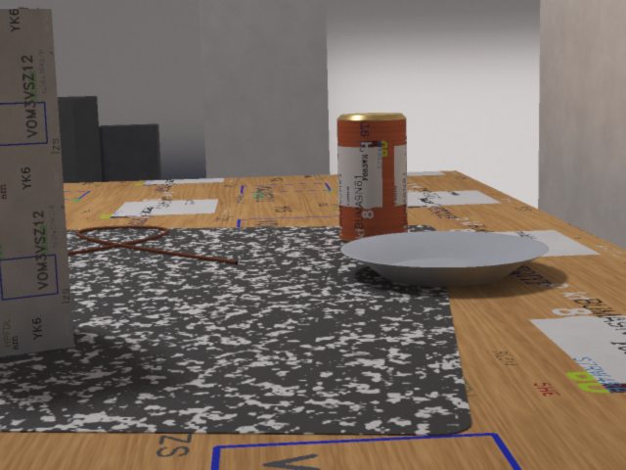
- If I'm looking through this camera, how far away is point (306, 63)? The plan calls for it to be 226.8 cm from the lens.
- 309.6 cm
